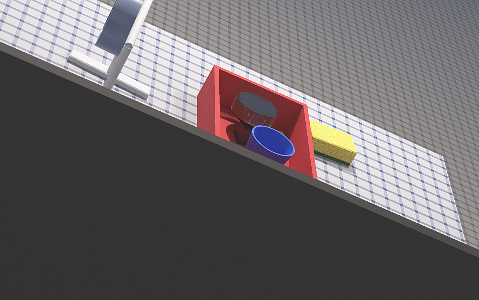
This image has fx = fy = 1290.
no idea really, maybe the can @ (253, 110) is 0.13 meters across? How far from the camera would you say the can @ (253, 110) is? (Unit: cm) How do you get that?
Real size ≈ 8.4 cm
Opposite edges: (234, 100), (274, 121)
Size in the image = √((274 - 234)² + (121 - 100)²) = 45 px
Distance from the camera = focal length × real size / size in the image = 1290 × 8.4 / 45 = 240.8 cm
